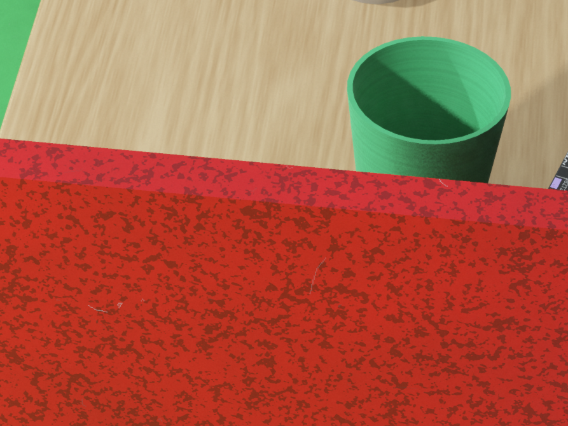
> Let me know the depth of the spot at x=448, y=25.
143.8 cm or so.
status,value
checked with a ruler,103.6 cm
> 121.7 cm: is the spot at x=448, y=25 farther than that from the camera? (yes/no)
no
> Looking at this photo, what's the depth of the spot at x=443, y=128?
92.4 cm from the camera.
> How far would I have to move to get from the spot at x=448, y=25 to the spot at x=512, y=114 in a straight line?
It comes to 6.6 cm.
